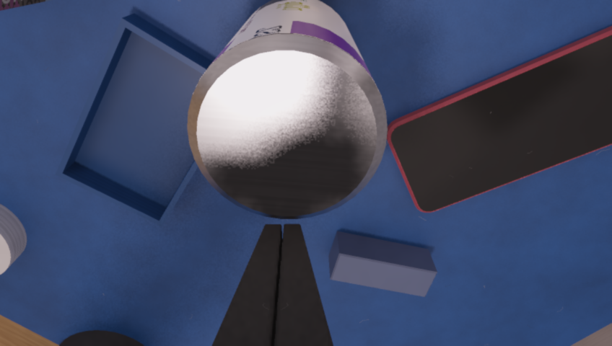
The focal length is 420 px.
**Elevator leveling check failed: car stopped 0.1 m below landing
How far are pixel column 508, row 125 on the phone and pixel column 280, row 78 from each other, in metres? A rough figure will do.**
about 0.18 m

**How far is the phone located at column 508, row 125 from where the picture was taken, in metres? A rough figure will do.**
about 0.25 m

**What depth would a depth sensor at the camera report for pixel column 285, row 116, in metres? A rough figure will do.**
about 0.13 m

